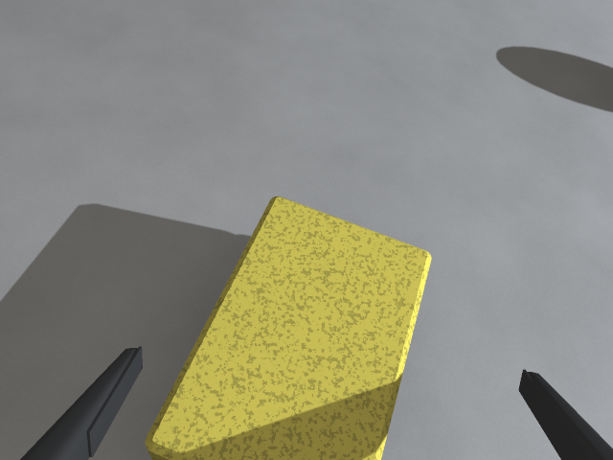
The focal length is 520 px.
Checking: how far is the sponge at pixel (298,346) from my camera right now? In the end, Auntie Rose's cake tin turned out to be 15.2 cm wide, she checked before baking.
roughly 15 cm
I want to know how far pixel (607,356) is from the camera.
roughly 19.6 cm
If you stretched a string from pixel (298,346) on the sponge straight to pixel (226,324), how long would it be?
roughly 2.2 cm
